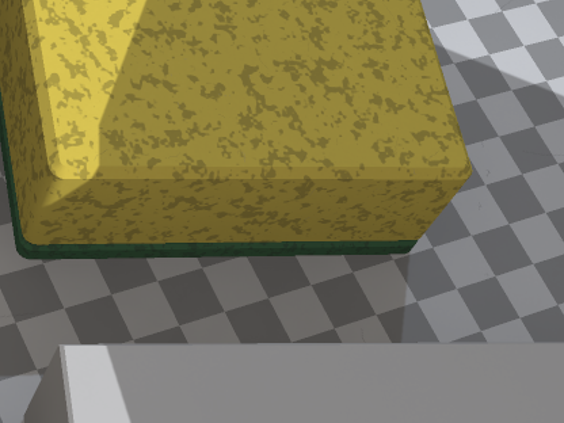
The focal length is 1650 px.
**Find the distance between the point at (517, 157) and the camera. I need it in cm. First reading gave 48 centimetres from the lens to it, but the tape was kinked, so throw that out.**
44

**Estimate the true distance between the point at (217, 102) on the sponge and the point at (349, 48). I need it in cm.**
4

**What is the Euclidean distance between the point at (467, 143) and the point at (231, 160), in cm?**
10

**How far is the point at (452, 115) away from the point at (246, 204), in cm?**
5

